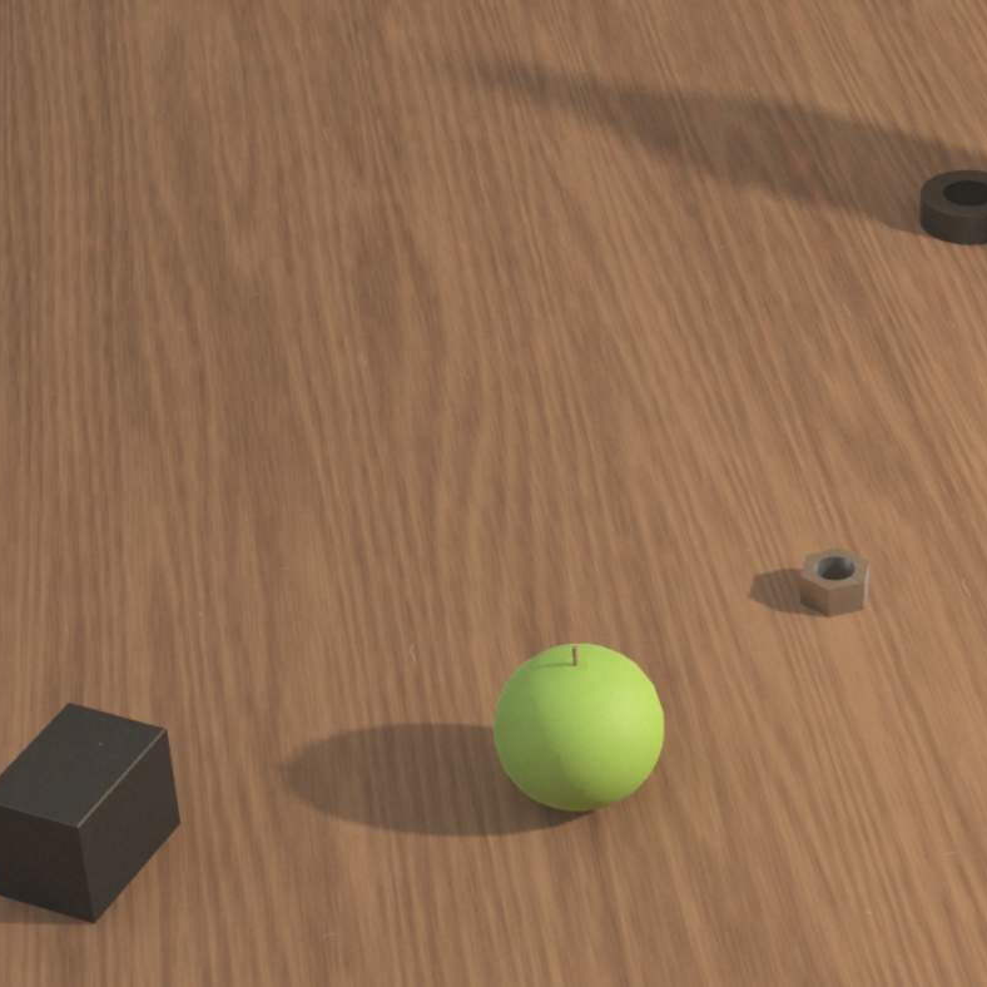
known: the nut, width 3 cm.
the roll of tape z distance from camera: 163 cm
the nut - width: 3 cm
